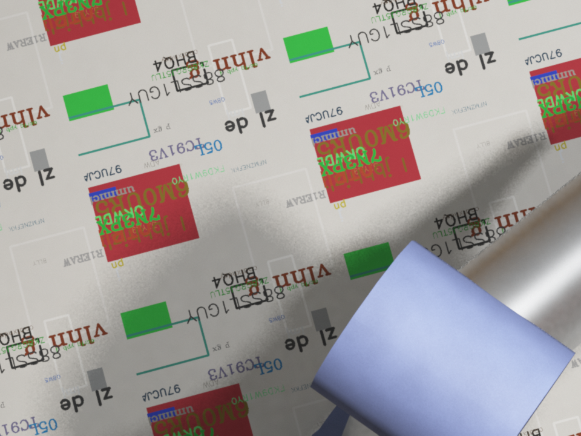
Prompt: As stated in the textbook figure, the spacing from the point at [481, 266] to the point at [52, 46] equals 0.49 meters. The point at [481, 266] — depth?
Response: The camera is 1.43 meters from the point at [481, 266].

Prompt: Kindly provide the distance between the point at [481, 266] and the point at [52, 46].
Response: It comes to 0.49 meters.

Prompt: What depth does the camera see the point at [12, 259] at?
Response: Depth: 1.82 meters.

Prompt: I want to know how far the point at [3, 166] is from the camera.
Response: The camera is 1.83 meters from the point at [3, 166].

